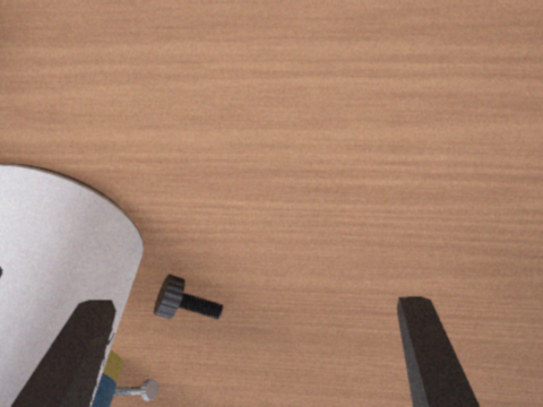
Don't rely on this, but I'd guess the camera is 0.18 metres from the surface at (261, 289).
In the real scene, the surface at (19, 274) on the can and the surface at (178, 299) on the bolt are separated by 0.078 metres, point to point.
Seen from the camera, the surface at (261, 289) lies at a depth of 0.225 metres.
